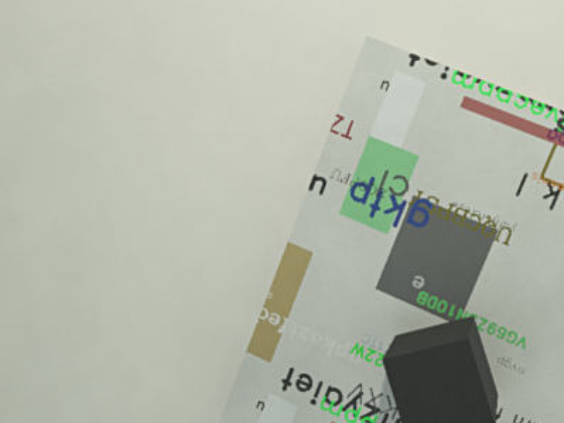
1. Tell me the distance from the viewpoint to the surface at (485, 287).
about 0.32 metres
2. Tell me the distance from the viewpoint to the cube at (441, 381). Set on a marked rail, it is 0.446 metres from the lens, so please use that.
0.446 metres
